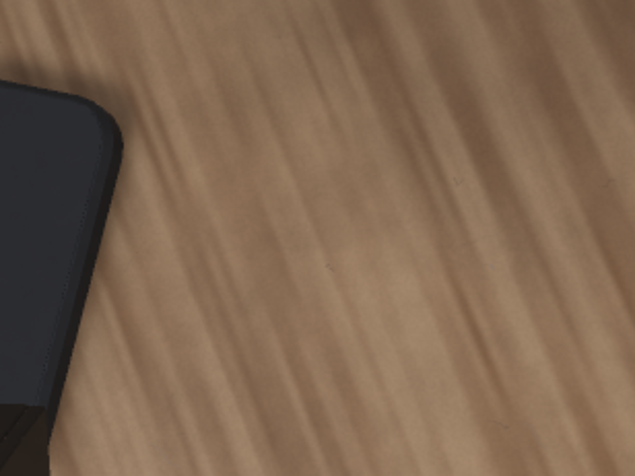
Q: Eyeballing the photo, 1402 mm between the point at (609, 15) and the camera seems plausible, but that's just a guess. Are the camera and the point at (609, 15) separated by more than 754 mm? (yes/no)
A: no
